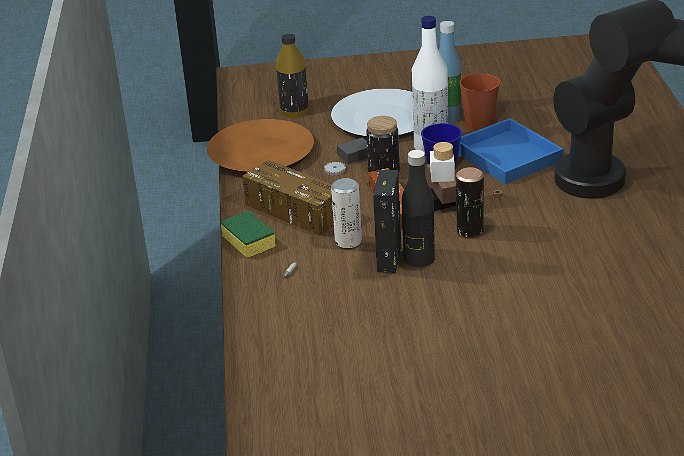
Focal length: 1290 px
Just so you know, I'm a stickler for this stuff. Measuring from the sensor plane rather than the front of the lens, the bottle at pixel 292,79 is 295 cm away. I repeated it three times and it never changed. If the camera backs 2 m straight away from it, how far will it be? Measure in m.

4.95

